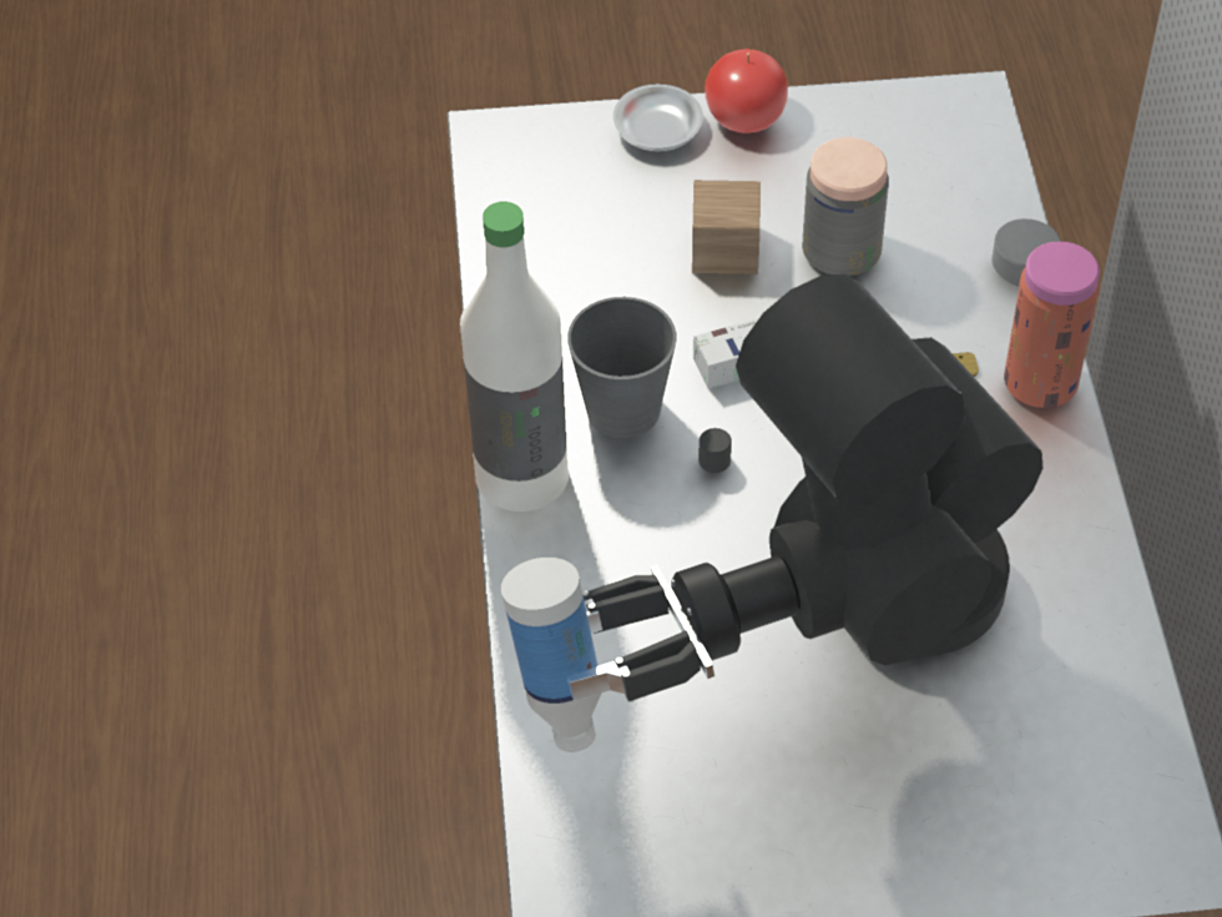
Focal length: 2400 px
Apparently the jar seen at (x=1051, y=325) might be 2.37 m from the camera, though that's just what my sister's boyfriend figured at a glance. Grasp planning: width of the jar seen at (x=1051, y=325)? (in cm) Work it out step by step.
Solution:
Depth ≈ 192.9 cm
Edge pixels: (1014, 317), (1088, 332)
Size in pixels = √((1088 - 1014)² + (332 - 317)²) = 76 px
Actual size = depth × size in pixels / focal length = 192.9 × 76 / 2400 = 6.1 cm
